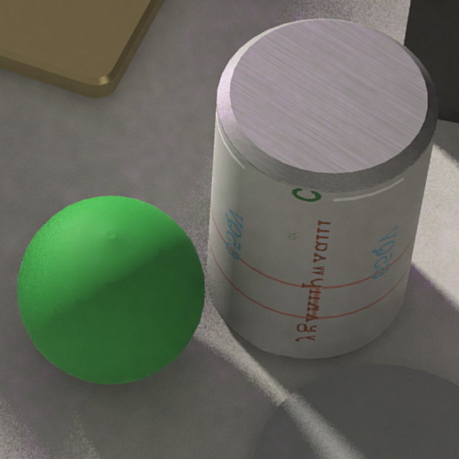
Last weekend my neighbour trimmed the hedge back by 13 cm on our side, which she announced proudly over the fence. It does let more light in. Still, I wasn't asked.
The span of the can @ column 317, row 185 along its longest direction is 13 cm.
